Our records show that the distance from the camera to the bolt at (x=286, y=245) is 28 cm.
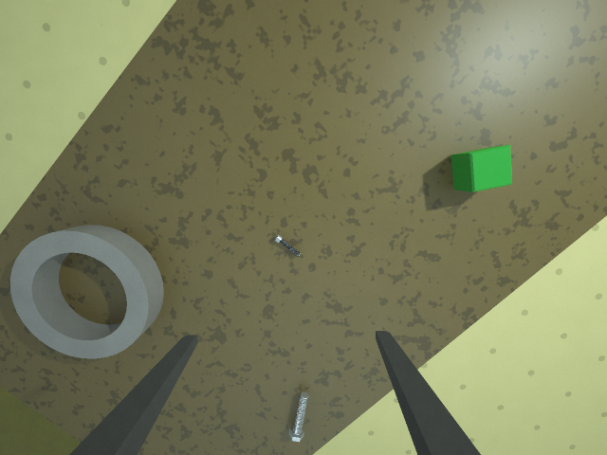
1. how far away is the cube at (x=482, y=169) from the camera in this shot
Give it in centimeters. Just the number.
23
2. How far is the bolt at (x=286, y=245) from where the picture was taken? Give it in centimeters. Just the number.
28
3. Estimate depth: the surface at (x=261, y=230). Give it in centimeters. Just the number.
28
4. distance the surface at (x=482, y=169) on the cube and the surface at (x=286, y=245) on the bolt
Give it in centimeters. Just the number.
19
